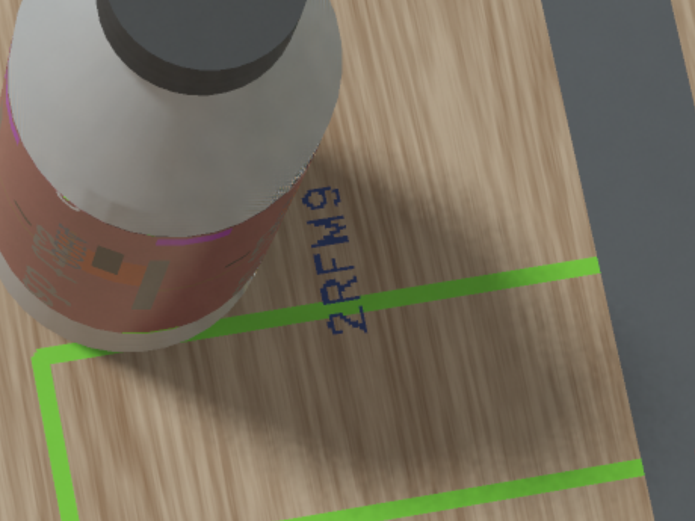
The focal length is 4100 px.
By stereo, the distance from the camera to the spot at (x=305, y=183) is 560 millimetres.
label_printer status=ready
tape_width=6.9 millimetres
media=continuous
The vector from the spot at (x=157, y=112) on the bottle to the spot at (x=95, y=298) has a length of 63 millimetres.
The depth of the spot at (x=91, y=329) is 541 millimetres.
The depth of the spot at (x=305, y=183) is 560 millimetres.
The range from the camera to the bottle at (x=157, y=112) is 466 millimetres.
